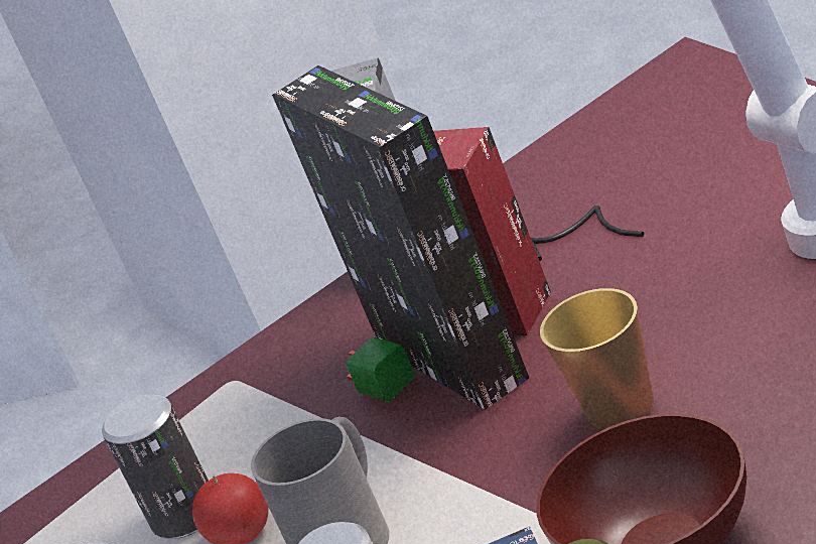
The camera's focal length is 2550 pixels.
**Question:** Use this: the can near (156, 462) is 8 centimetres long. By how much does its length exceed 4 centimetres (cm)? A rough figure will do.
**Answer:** 4 centimetres.

